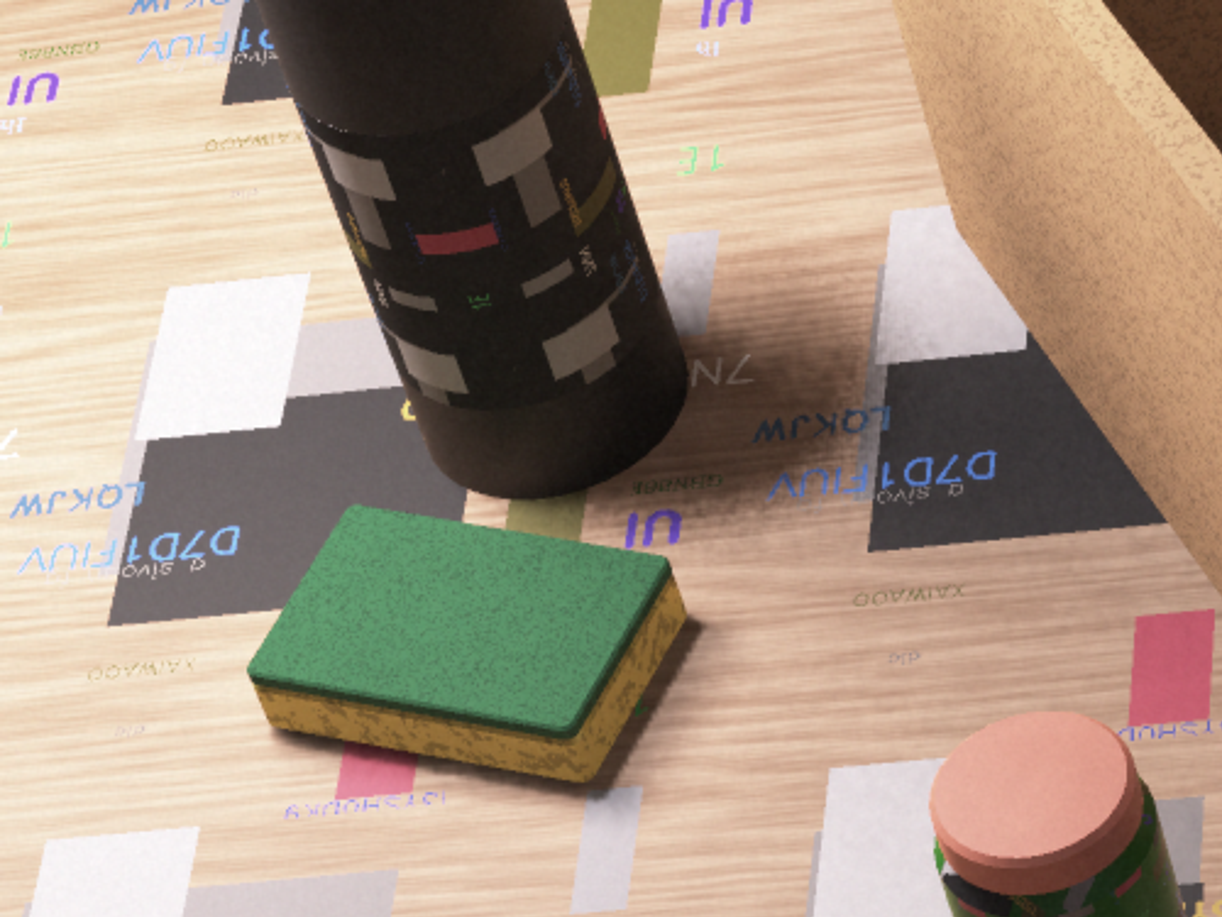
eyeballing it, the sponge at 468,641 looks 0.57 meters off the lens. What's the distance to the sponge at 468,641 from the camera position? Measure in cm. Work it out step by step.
Real span ≈ 12.0 cm
Opposite edges: (283, 607), (651, 674)
Span in the image = √((651 − 283)² + (674 − 607)²) = 374 px
Focal length ≈ 6210 px
Depth = focal length × real span ÷ span in the image = 6210 × 12.0 ÷ 374 = 199.3 cm
